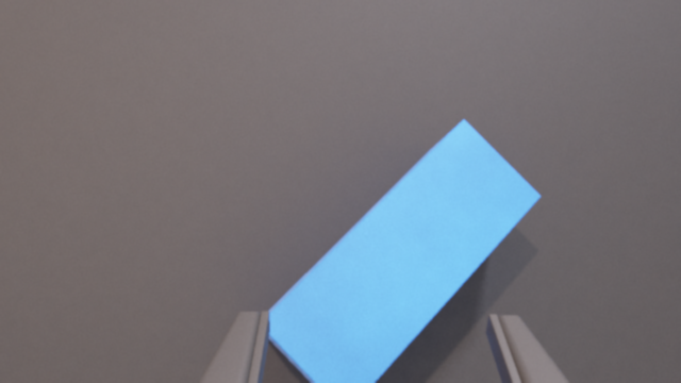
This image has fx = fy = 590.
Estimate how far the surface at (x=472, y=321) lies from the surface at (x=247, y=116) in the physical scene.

5.9 inches

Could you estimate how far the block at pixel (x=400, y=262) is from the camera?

9.4 inches

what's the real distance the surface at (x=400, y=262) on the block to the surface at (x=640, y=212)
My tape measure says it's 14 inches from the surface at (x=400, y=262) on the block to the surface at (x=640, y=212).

14 inches

